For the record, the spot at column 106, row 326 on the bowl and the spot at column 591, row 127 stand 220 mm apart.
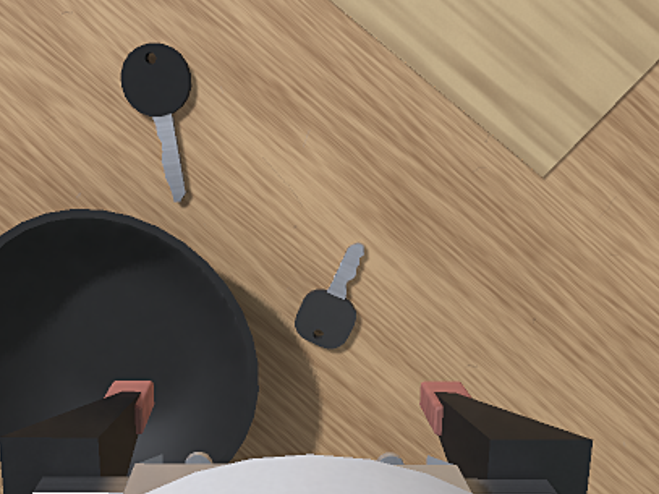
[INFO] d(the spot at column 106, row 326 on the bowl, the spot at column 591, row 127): 220 mm
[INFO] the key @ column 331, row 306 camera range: 271 mm
